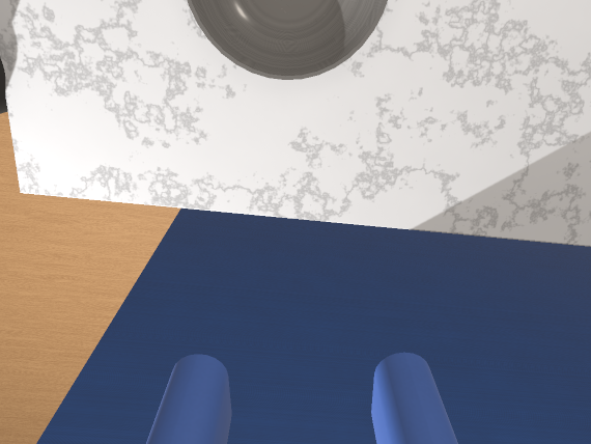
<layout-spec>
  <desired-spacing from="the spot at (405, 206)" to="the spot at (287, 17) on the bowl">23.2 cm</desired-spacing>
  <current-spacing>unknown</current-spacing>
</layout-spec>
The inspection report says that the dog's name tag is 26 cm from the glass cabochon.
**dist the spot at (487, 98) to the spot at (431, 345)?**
roughly 49.6 cm

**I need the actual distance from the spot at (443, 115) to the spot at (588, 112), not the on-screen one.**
roughly 12.9 cm

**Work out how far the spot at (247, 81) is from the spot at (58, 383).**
roughly 176.3 cm

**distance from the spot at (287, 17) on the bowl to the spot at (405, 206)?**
roughly 20 cm

